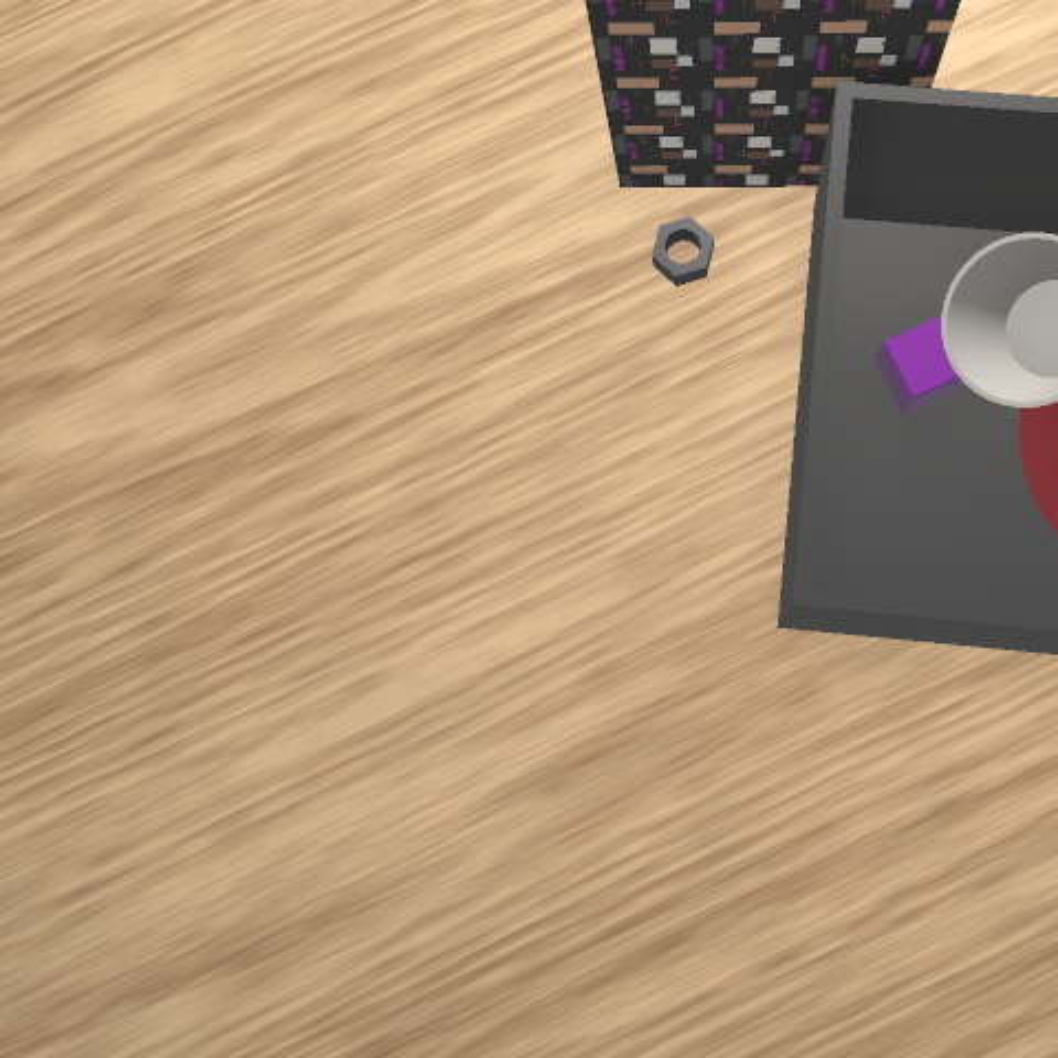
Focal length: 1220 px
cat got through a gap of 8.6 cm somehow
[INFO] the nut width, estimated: 4 cm
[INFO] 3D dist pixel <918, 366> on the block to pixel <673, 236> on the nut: 19.5 cm
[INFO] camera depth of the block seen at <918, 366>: 79.2 cm
